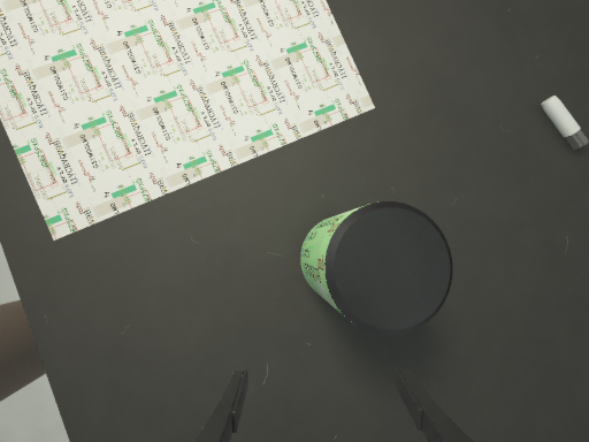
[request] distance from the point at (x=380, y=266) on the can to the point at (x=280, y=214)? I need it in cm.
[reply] 12.5
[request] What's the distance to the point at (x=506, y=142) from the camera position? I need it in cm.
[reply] 30.7
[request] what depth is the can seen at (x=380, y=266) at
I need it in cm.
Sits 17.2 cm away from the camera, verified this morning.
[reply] 17.2
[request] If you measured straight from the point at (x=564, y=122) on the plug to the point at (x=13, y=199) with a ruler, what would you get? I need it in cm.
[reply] 49.3
